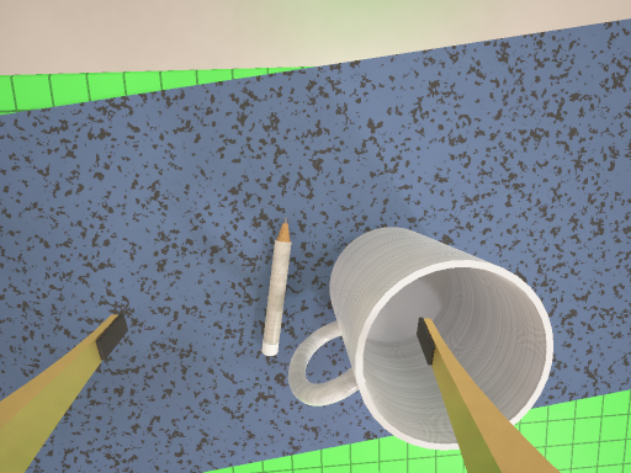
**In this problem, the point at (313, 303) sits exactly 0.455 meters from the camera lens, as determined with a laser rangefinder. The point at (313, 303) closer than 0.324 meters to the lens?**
No

